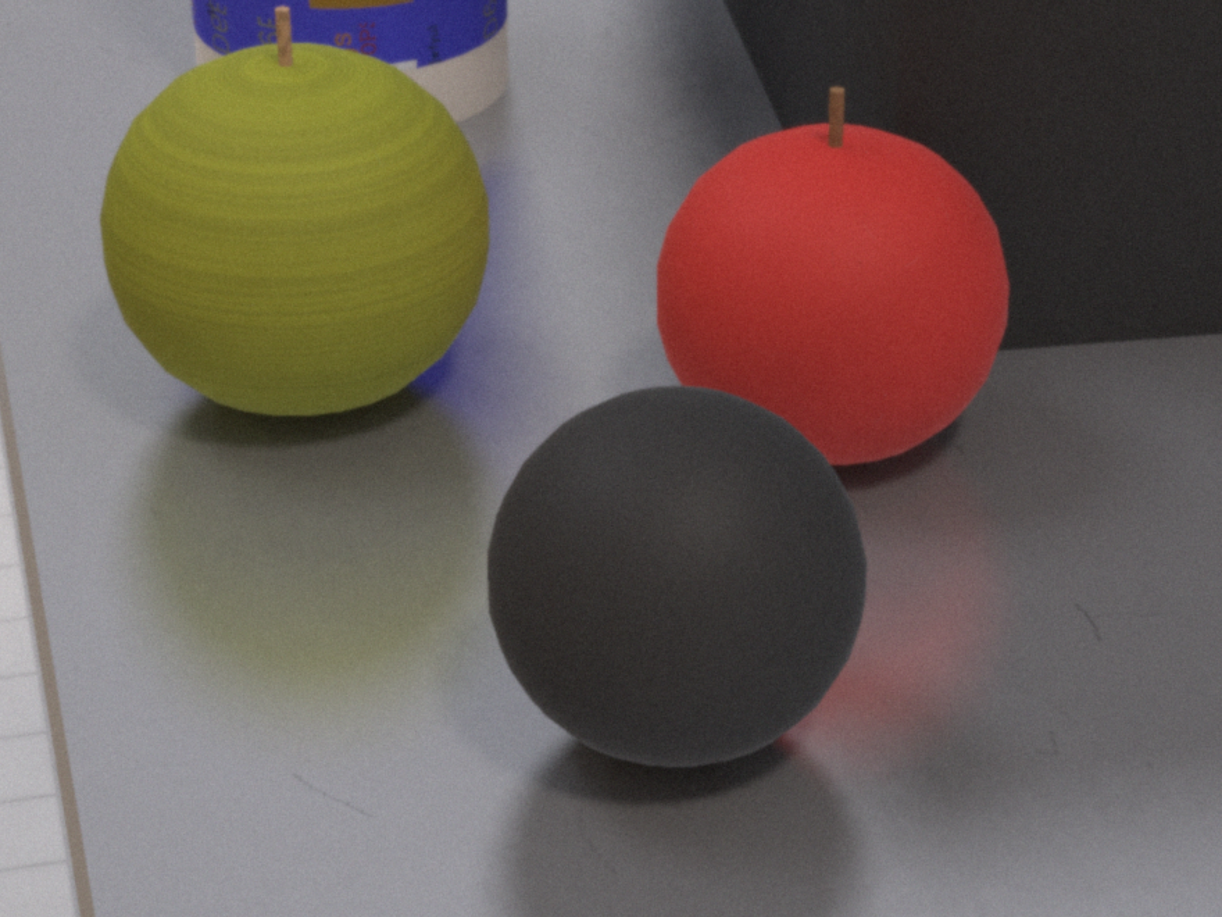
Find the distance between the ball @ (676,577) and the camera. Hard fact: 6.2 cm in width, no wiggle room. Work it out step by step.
Actual size ≈ 6.2 cm (from the question)
Endpoints: (488, 576), (865, 576)
Apparent size = 865 - 488 = 377 px
Focal length ≈ 3200 px
Distance from the camera = focal length * actual size / apparent size = 3200 * 6.2 / 377 = 52.6 cm
